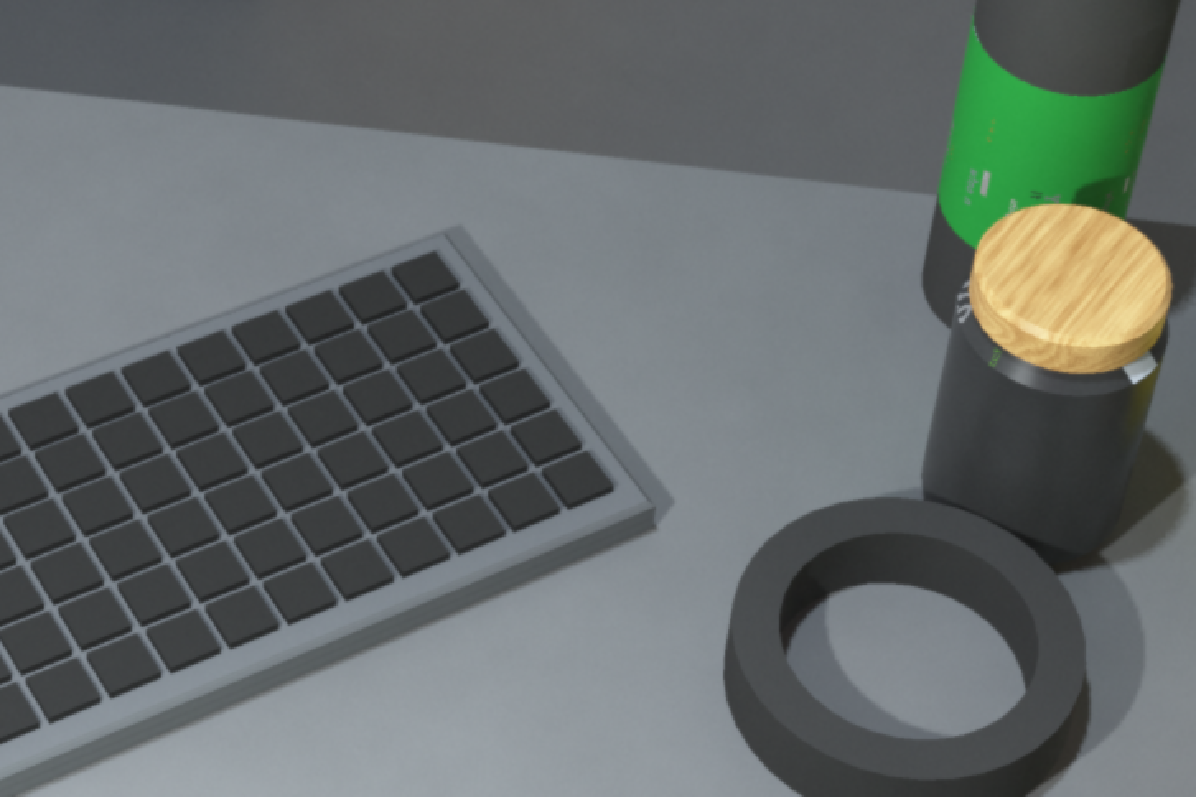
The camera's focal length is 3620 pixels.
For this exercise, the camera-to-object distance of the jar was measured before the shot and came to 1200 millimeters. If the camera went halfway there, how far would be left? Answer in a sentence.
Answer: That comes to 600 millimeters.
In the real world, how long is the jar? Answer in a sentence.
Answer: The longest visible dimension of the jar is 116 millimeters.
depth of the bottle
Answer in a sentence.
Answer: The z-distance from the camera to the bottle is 1226 millimeters.
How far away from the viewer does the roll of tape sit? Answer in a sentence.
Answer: The camera sees the roll of tape at a depth of 1250 millimeters.
